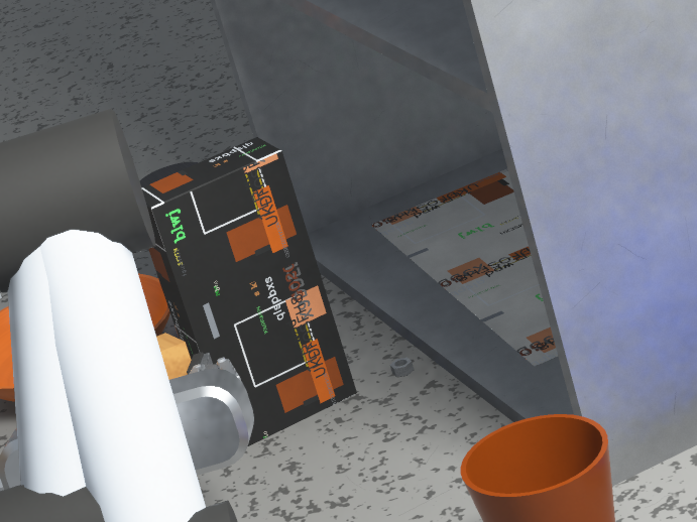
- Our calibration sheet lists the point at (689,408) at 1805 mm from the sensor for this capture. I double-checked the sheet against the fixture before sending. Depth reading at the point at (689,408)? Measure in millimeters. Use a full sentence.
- The point at (689,408) sits 1805 mm from the camera.
